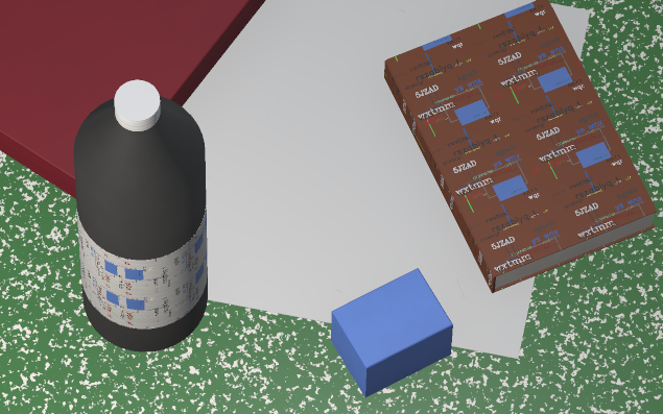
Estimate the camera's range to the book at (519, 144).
4.17 metres.
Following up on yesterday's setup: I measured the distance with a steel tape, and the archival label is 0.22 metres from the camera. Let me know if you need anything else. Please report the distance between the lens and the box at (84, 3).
4.2 metres.
